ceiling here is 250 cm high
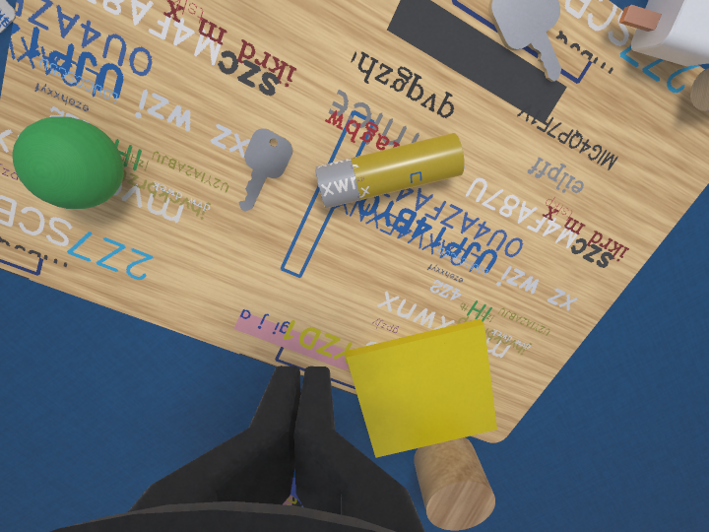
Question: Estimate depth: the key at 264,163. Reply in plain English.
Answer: It's 19.4 cm away.

